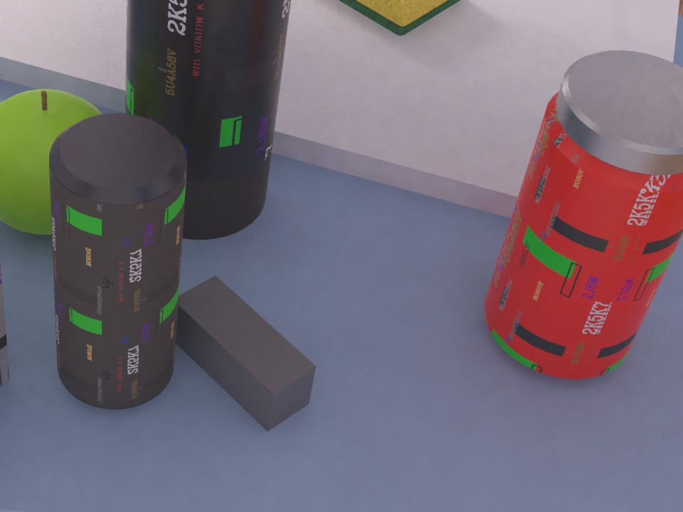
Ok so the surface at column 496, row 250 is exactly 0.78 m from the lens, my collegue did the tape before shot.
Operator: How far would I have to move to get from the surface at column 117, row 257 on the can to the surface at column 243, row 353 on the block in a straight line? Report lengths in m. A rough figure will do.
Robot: about 0.11 m
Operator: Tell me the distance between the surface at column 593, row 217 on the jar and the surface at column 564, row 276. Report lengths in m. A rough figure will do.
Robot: about 0.04 m
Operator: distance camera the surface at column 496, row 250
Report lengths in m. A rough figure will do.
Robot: 0.78 m
